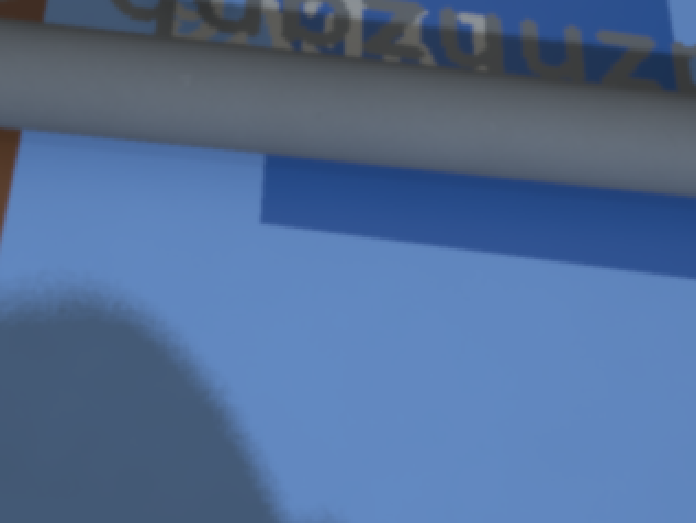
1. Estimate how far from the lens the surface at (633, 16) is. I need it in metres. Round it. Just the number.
0.16
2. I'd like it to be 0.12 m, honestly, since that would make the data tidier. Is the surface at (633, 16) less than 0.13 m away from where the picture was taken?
No
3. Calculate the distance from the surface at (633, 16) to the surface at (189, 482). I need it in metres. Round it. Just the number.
0.09
